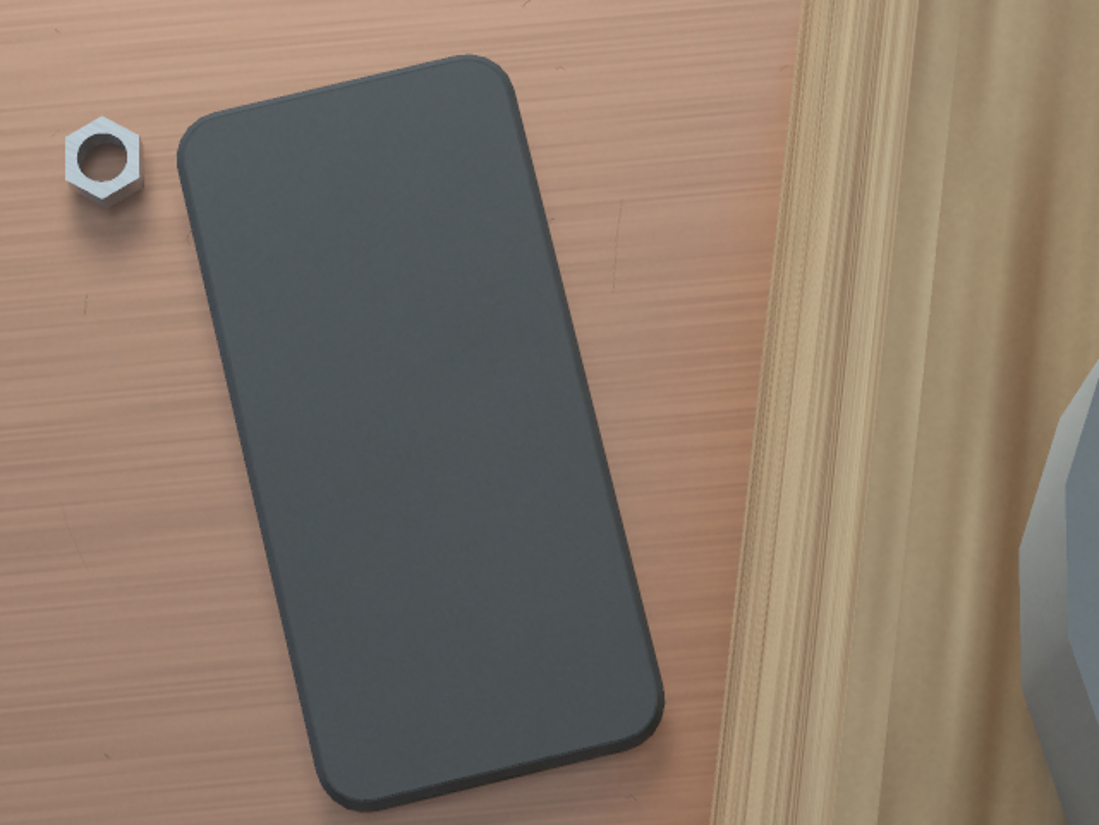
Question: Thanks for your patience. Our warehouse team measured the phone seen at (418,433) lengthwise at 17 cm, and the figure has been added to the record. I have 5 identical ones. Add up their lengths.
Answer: 85 cm

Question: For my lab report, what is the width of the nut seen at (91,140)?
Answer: 1.8 cm

